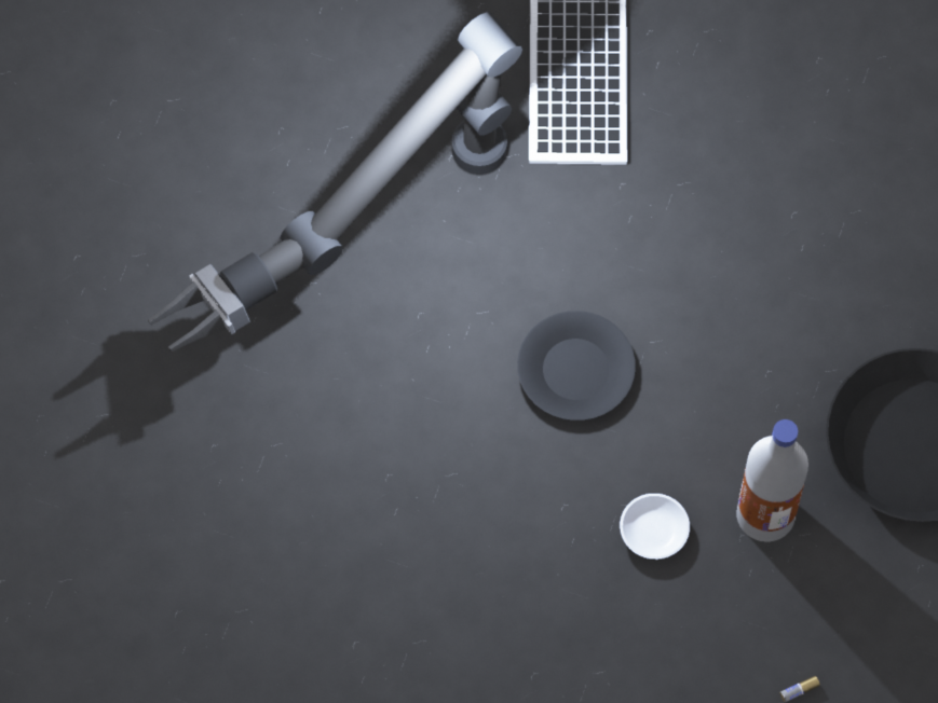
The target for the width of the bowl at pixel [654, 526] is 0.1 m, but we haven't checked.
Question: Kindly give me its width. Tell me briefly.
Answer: 0.09 m

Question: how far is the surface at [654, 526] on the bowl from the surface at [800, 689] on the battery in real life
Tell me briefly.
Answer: Straight line: 0.29 m.

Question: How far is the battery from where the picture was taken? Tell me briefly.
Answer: It's roughly 5.04 m from the lens.

